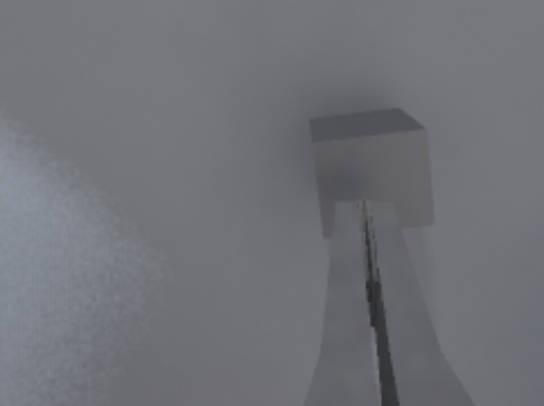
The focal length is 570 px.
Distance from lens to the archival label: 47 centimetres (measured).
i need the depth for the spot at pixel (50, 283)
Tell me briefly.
Depth: 22.4 centimetres.
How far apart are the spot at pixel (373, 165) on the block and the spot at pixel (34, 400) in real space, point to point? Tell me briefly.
About 16.4 centimetres, straight-line.
